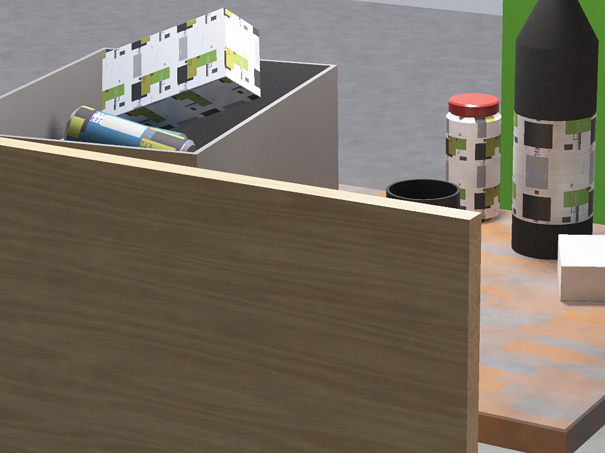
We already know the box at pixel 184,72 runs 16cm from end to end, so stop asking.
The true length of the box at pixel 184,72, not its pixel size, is 16cm.
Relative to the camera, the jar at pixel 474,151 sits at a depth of 193cm.
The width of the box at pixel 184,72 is 9cm.
